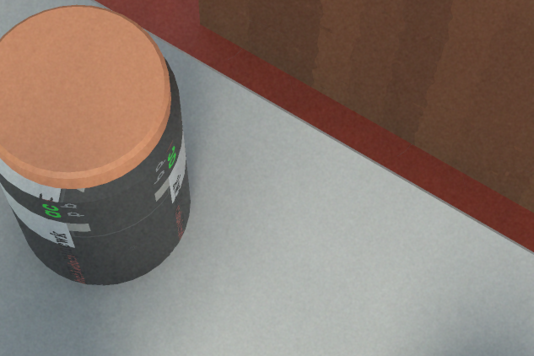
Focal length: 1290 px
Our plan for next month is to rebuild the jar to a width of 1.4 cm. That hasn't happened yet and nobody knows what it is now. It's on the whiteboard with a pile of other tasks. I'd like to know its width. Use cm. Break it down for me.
Distance from the camera ≈ 54.4 cm
Opposite edges: (1, 185), (179, 102)
Size in pixels = √((179 - 1)² + (185 - 102)²) = 196 px
Physical size = distance from the camera · size in pixels / focal length = 54.4 · 196 / 1290 = 8.3 cm
